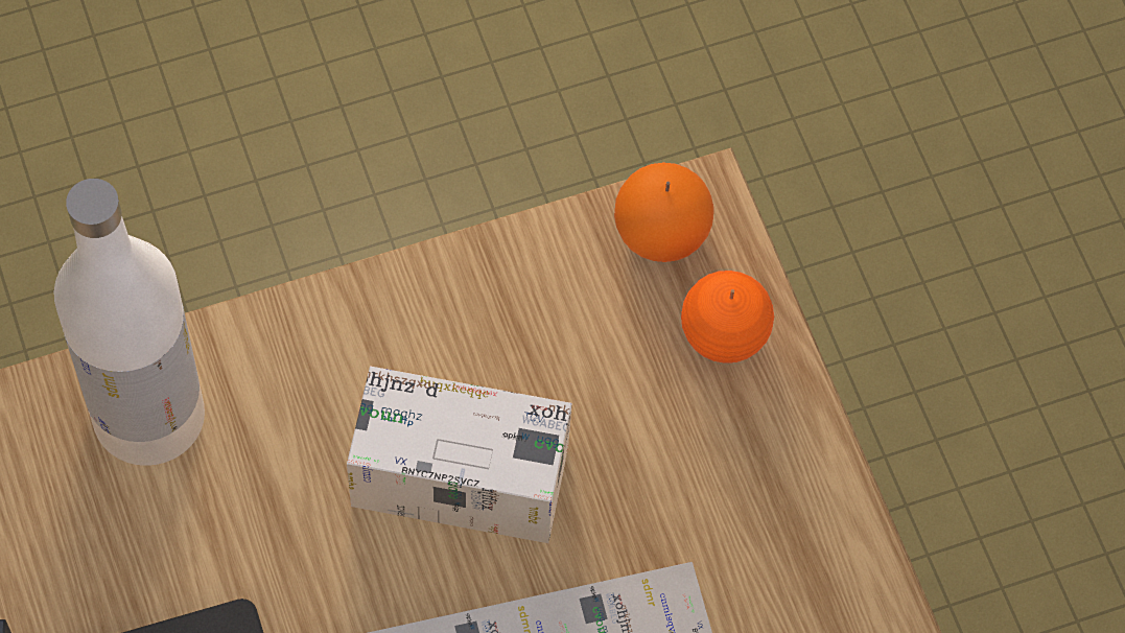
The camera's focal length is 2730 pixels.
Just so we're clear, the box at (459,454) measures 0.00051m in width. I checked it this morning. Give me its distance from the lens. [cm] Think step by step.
0.00051m can't be right, so I'll go by the picture.
True size: about 9.8 cm
Endpoints: (444, 524), (470, 384)
Apparent size = sqrt((470 - 444)^2 + (524 - 384)^2) = 142 px
Depth = focal length * true size / apparent size = 2730 * 9.8 / 142 = 188.4 cm
